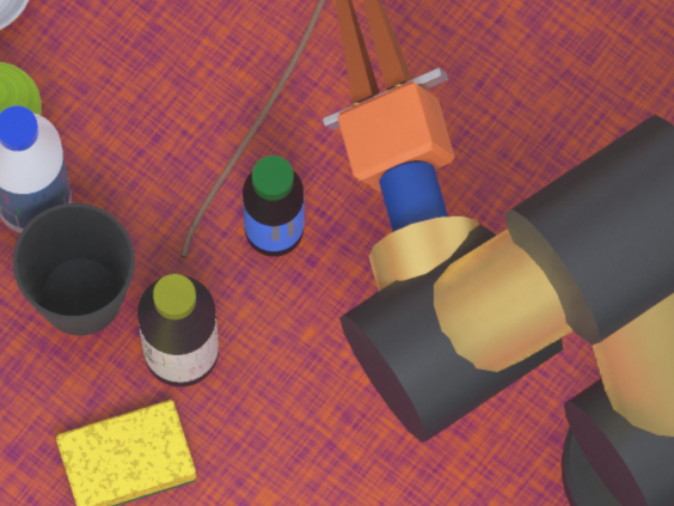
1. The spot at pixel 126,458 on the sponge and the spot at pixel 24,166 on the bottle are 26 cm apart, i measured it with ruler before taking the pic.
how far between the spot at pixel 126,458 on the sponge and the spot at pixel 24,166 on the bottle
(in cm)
26 cm, going by the figure you gave.
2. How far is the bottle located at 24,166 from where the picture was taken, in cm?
Depth: 305 cm.
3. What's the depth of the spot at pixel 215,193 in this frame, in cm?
Depth: 320 cm.
